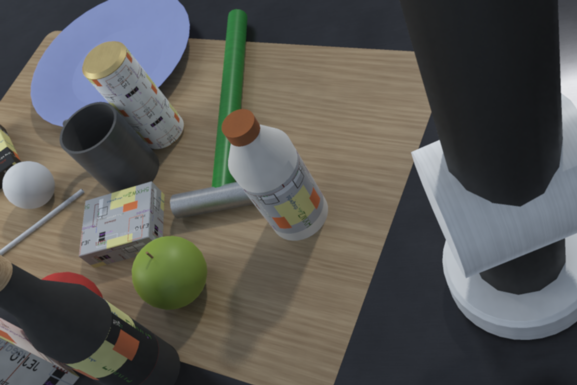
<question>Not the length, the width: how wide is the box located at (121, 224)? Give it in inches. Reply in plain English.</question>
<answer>Around 3.6 inches, I'd say.</answer>
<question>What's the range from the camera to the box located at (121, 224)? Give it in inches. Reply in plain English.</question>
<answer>Its depth is about 28 inches.</answer>
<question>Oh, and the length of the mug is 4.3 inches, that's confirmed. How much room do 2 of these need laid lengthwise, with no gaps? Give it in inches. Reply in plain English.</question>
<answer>It works out to 8.6 inches.</answer>
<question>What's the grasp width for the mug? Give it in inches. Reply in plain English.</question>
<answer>2.8 inches</answer>
